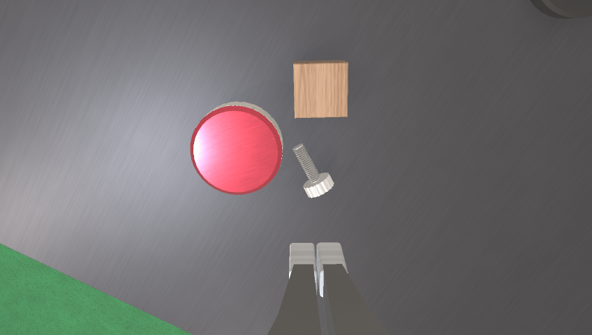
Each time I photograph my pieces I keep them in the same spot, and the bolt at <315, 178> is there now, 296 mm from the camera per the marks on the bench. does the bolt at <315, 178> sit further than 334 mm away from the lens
No.
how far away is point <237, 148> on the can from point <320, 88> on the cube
67 mm.
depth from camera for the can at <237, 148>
277 mm.
